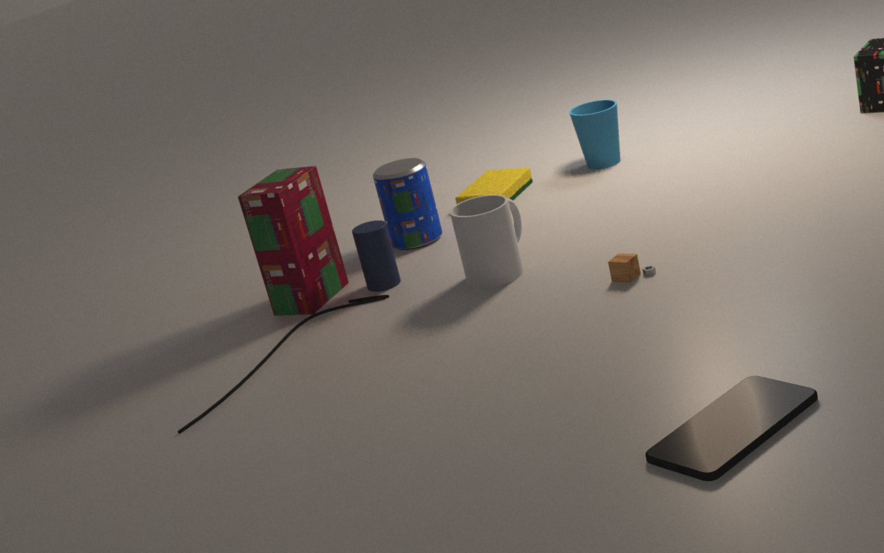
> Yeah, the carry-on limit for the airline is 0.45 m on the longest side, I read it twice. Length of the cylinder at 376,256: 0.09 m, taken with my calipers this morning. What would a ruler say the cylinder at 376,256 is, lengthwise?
0.09 m
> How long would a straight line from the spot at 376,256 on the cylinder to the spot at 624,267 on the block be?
0.33 m
